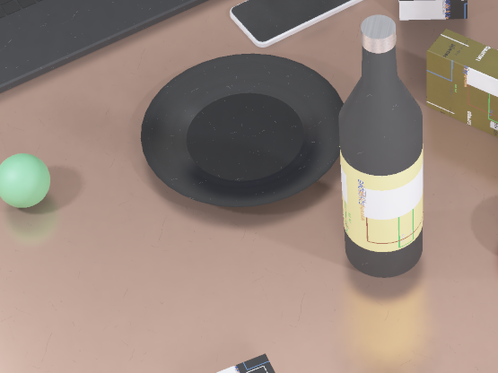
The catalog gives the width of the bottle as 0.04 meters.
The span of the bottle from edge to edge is 0.04 meters.
